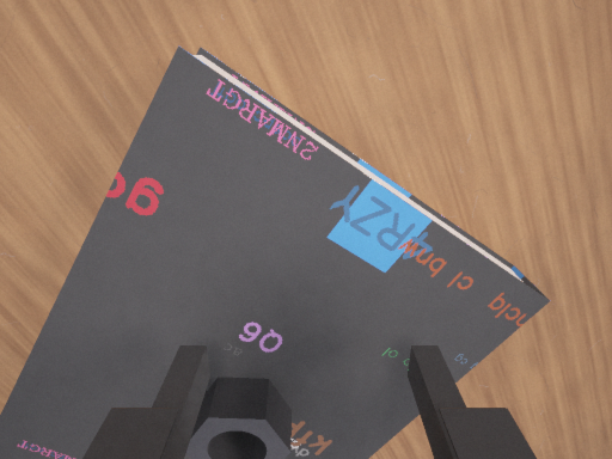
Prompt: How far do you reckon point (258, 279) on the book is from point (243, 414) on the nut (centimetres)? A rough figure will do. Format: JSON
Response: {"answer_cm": 5}

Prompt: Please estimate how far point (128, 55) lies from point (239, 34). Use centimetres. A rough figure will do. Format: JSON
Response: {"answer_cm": 4}

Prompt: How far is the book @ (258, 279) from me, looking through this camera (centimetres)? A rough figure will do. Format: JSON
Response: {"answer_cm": 14}

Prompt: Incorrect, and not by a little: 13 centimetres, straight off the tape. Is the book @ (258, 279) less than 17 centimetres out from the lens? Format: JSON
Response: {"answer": true}

